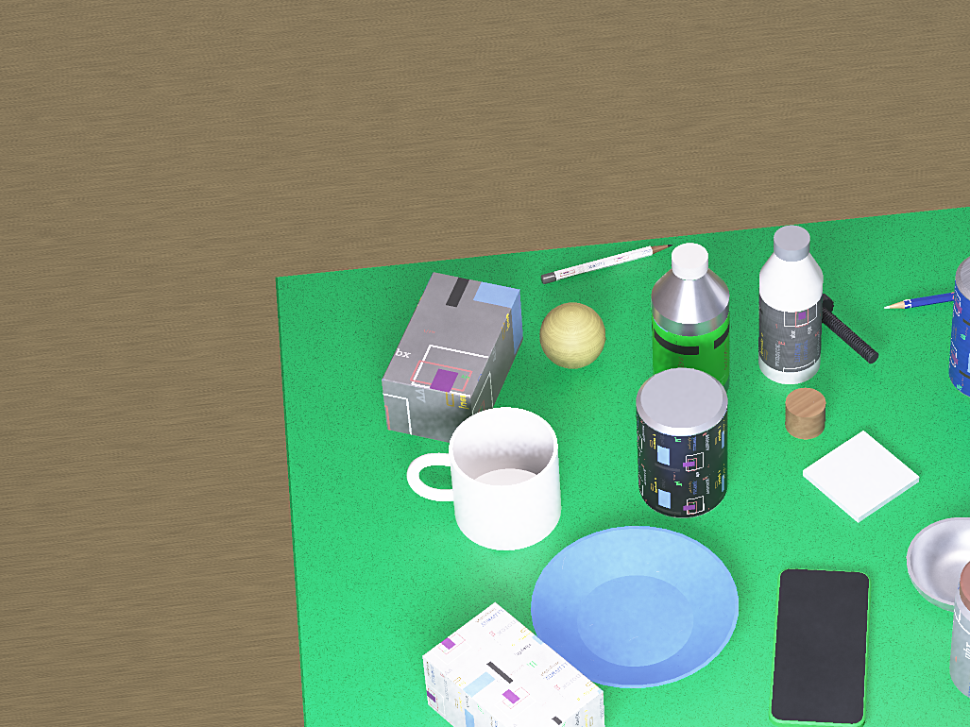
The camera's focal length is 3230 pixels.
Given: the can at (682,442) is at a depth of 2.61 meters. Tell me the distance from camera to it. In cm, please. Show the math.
Distance = 261.0 cm (as stated)
So the depth is 261.0 cm.
